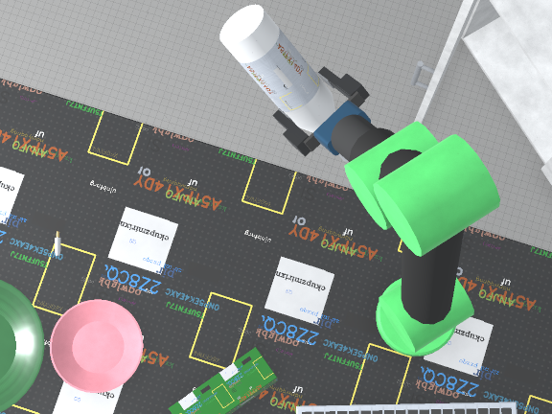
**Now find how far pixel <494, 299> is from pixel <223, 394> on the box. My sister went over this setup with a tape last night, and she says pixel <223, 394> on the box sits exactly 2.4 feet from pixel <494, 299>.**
2.4 feet

